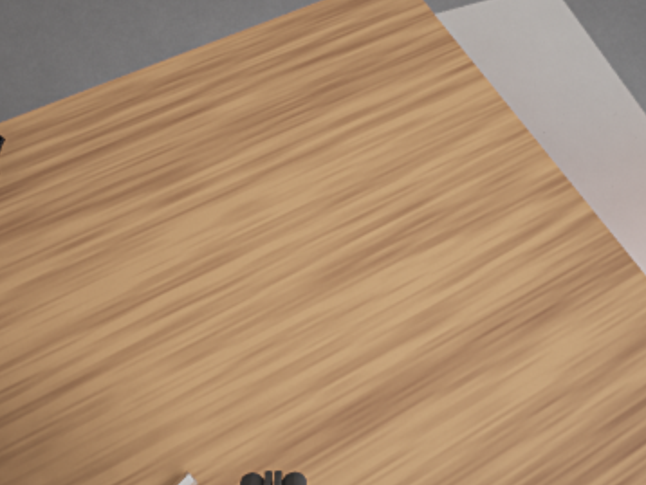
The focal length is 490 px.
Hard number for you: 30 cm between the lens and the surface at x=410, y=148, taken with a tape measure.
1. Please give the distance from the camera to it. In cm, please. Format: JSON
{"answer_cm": 30}
